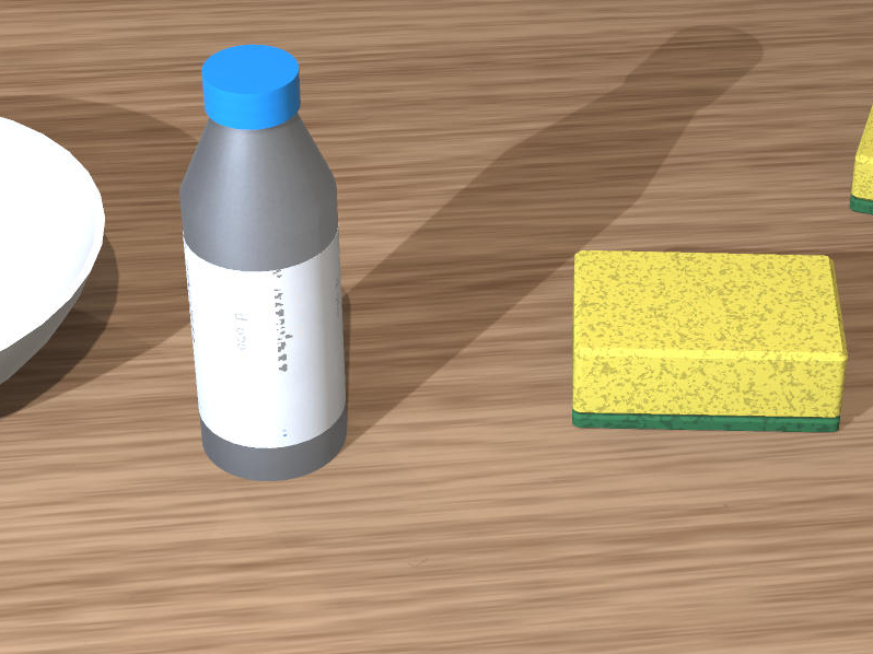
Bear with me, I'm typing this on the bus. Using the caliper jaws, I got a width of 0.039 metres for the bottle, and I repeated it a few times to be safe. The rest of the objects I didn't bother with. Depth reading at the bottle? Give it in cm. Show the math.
True span ≈ 3.9 cm (as stated)
Edge pixels: (186, 267), (340, 258)
Apparent span = √((340 - 186)² + (267 - 258)²) = 154 px
Focal length ≈ 2280 px
Depth = focal length × true span / apparent span = 2280 × 3.9 / 154 = 57.7 cm
